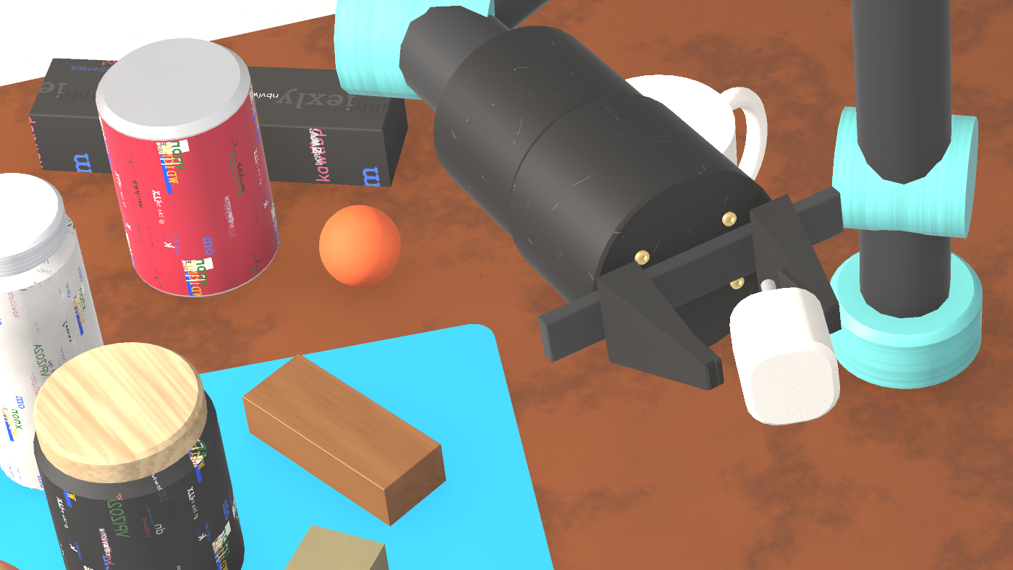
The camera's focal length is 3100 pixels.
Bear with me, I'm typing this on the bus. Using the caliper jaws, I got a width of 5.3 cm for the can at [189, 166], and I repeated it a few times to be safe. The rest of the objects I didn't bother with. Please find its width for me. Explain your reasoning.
Real size ≈ 5.3 cm (your figure)
There's nothing to calculate: the width is 5.3 cm.
